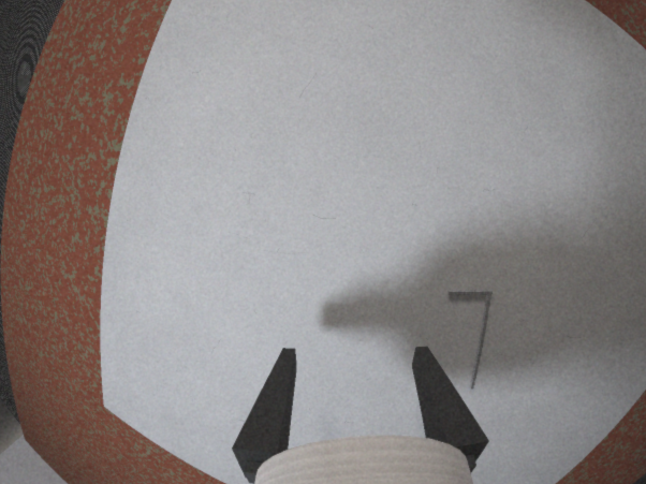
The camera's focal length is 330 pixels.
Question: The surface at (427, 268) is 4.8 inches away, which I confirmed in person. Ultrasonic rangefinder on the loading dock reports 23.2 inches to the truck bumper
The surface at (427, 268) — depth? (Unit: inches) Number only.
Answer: 4.8

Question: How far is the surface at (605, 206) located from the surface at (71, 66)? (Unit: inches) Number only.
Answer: 11.1

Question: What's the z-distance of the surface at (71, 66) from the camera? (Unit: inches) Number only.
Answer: 5.2

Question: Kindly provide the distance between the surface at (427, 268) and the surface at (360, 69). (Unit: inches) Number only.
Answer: 3.1

